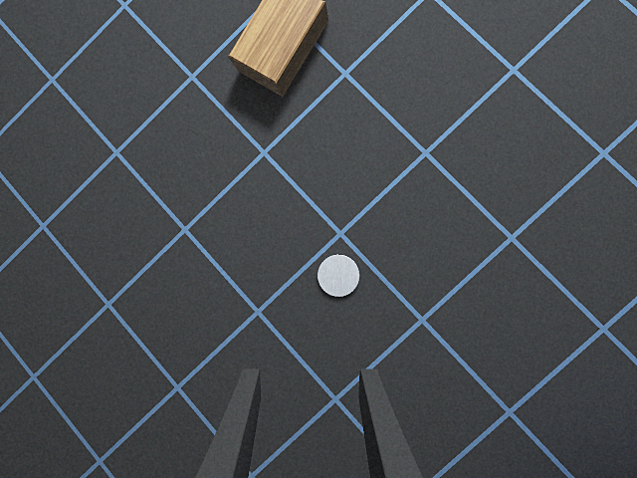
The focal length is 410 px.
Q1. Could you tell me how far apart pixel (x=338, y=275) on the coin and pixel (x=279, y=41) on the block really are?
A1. approximately 117 mm

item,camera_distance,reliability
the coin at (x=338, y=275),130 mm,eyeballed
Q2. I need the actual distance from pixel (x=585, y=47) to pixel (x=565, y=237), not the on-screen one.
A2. approximately 92 mm

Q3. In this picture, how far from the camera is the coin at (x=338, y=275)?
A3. approximately 205 mm

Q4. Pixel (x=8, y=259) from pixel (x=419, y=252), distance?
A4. approximately 224 mm

